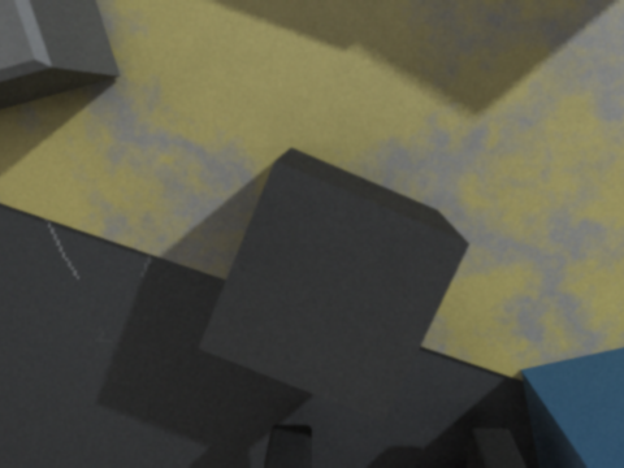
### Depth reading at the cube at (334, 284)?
about 101 millimetres

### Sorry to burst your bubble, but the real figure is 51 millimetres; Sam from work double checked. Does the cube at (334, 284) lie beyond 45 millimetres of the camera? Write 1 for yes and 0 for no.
1

